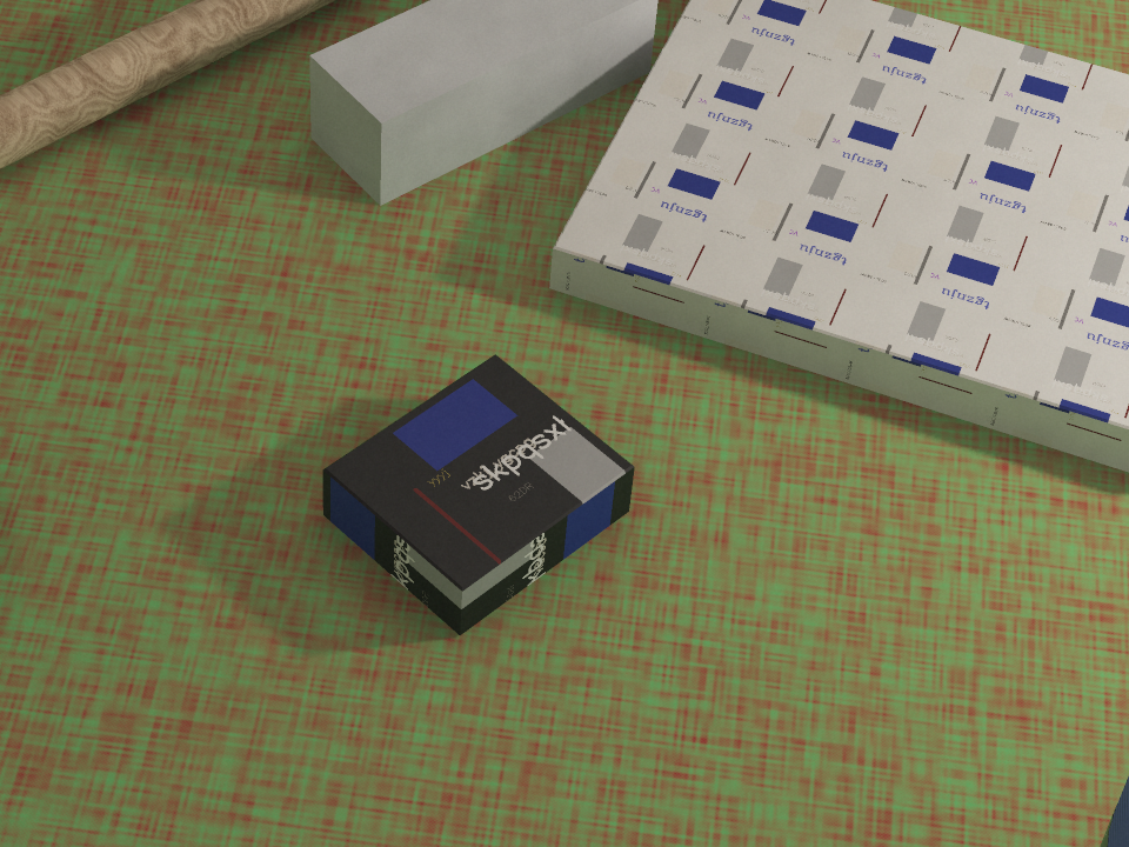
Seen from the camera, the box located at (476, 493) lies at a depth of 892 mm.
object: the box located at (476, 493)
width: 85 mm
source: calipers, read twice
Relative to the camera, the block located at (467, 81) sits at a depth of 1003 mm.
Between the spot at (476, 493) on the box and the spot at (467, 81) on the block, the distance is 190 mm.
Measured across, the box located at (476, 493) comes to 85 mm.
